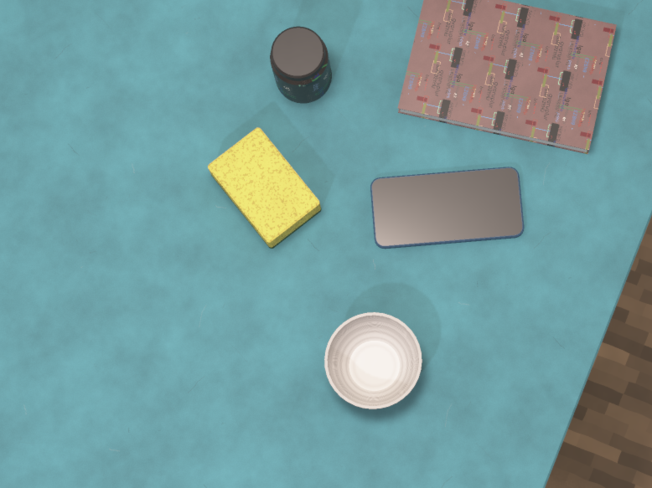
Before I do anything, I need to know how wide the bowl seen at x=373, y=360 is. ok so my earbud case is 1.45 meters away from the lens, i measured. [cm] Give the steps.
Depth ~ 234.0 cm
Edges: (338, 394), (407, 326)
Apparent size = sqrt((407 - 338)**2 + (394 - 326)**2) = 97 px
Focal length ~ 2250 px
Actual size = depth * apparent size / focal length = 234.0 * 97 / 2250 = 10.1 cm
